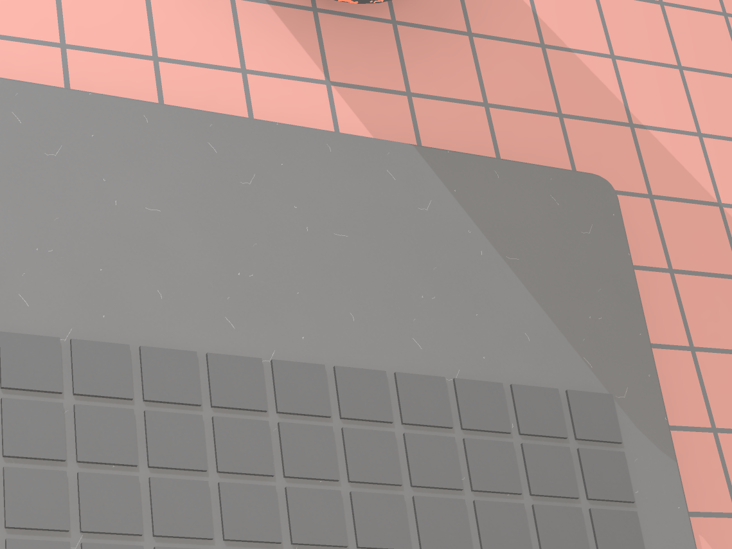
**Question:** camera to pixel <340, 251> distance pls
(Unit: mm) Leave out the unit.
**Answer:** 545

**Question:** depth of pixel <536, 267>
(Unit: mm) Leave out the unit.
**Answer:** 575

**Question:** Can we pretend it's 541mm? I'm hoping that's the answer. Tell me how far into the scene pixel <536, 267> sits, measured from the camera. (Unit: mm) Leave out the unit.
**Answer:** 575

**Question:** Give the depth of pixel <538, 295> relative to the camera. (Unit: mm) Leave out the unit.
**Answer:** 569

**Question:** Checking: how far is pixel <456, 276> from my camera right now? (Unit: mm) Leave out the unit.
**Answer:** 559

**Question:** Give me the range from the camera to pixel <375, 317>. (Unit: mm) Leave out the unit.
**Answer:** 538

